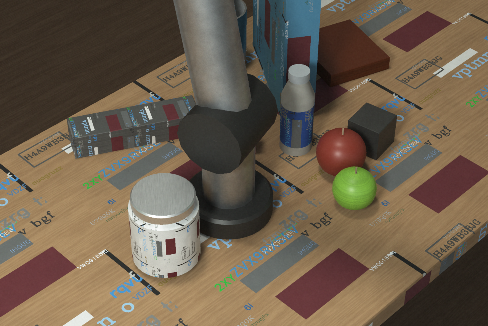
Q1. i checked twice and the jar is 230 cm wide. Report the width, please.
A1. That 230 cm doesn't fit this picture. I'd estimate 9 cm.

